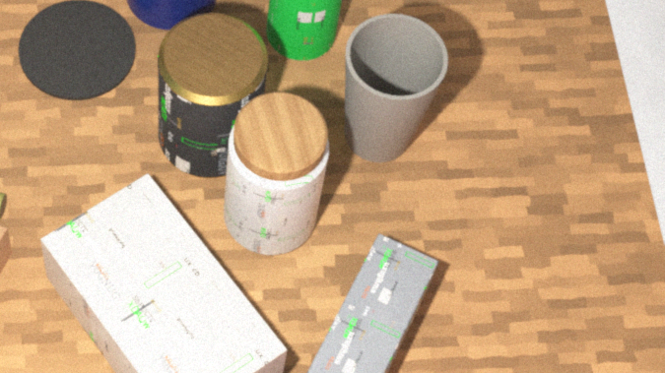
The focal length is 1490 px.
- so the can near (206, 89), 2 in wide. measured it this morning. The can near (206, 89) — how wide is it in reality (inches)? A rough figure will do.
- 2 in
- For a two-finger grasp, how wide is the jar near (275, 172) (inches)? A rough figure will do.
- 2 in
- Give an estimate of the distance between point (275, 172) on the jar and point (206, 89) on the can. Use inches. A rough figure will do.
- 2 in
